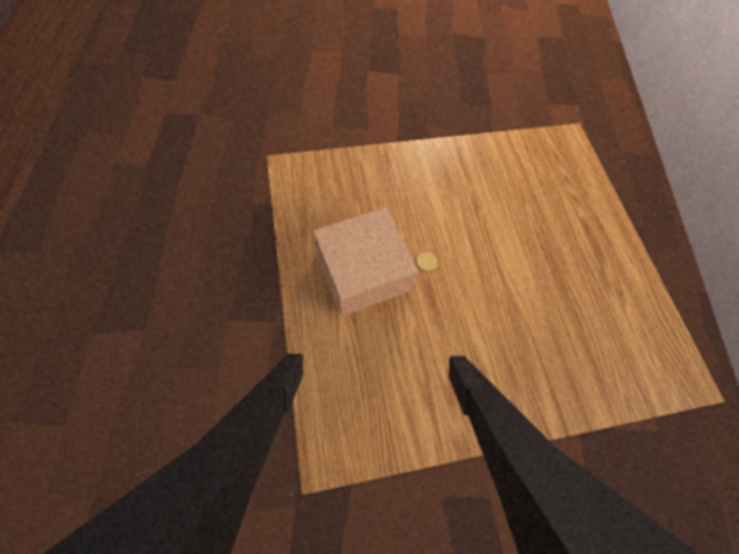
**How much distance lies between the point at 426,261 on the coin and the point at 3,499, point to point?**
approximately 437 millimeters

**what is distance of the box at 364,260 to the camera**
approximately 356 millimeters

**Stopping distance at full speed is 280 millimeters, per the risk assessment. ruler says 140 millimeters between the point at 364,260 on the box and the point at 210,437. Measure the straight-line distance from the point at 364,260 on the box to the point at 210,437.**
140 millimeters

